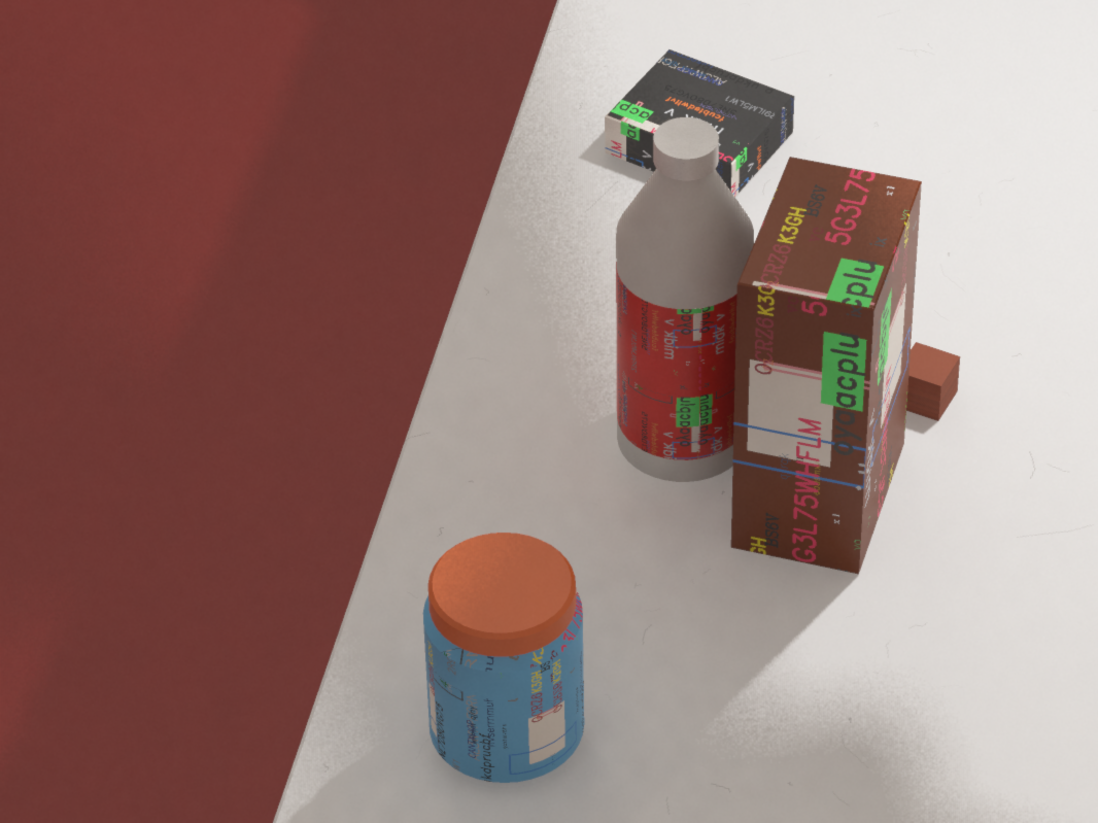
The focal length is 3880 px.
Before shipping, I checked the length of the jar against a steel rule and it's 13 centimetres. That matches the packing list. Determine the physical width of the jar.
8 centimetres wide.
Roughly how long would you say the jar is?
13 centimetres end to end.
